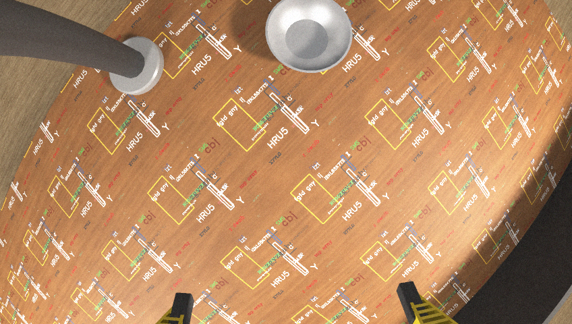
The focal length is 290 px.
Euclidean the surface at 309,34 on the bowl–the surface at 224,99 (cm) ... 15.6
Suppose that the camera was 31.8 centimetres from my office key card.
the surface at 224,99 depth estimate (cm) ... 41.2
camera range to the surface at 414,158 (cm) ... 43
